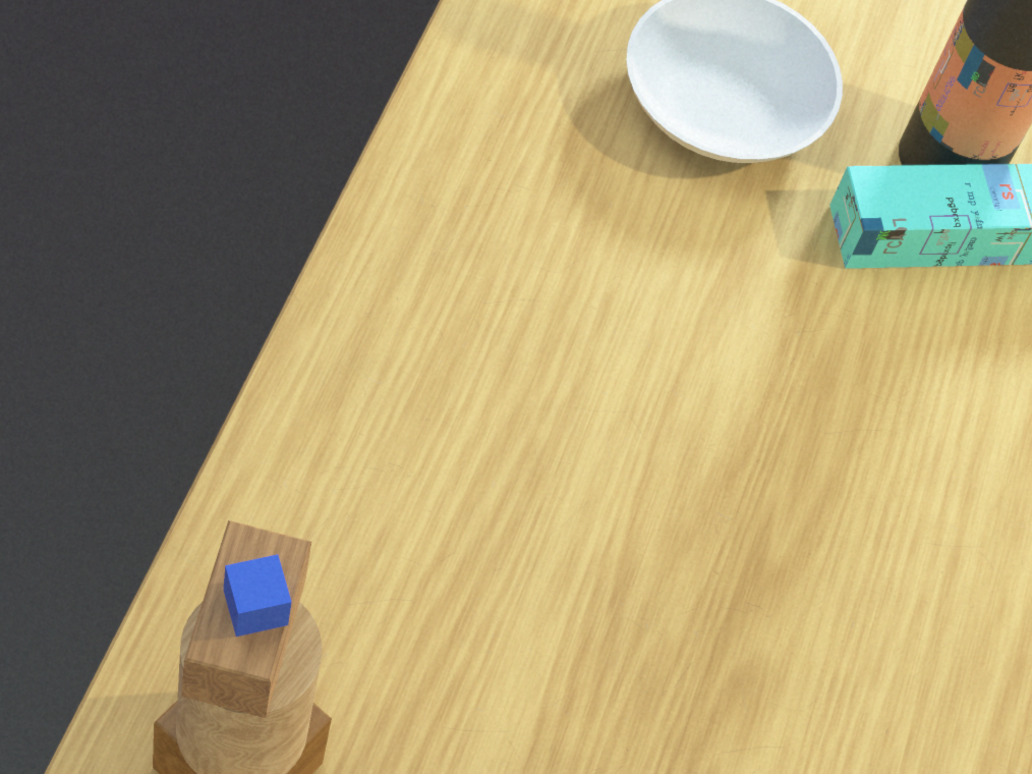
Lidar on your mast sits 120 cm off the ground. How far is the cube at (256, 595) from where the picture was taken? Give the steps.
True size ≈ 2.3 cm
Opposite edges: (227, 602), (287, 588)
Size in the image = √((287 − 227)² + (602 − 588)²) = 62 px
Focal length ≈ 2230 px
Depth = focal length × true size / size in the image = 2230 × 2.3 / 62 = 82.7 cm
